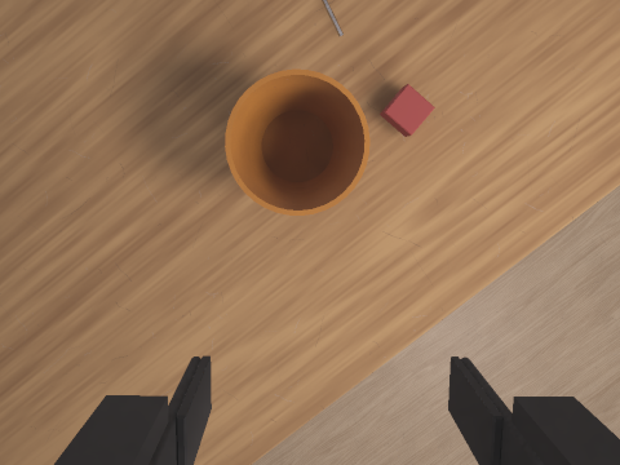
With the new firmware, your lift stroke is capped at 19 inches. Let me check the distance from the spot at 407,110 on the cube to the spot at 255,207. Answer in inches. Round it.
5 inches
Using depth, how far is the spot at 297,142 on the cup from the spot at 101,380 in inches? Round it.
9 inches
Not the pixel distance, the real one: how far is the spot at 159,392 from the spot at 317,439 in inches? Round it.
33 inches
